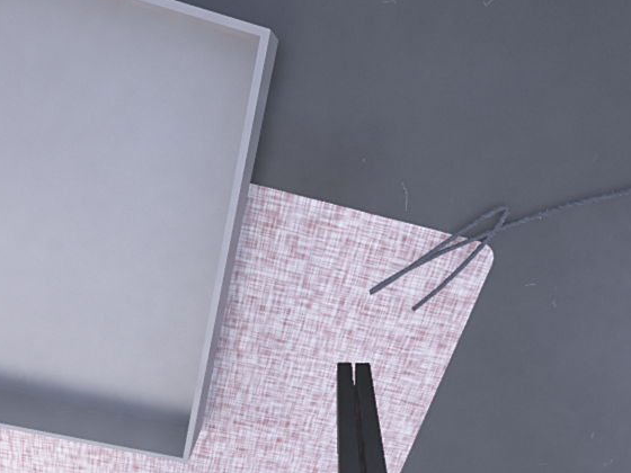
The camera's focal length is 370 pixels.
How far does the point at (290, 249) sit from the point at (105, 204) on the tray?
About 12.5 cm.
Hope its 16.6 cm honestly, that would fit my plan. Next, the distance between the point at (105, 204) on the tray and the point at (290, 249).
About 12.5 cm.
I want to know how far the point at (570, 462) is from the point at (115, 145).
About 44.1 cm.
